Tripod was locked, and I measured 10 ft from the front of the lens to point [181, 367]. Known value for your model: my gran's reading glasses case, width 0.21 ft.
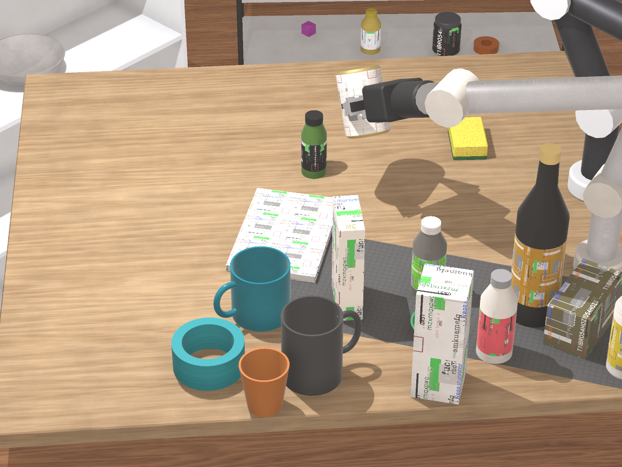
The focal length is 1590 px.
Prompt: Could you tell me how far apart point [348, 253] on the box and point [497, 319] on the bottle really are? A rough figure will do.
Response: ~1 ft

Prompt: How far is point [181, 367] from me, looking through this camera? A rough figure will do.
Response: 10 ft

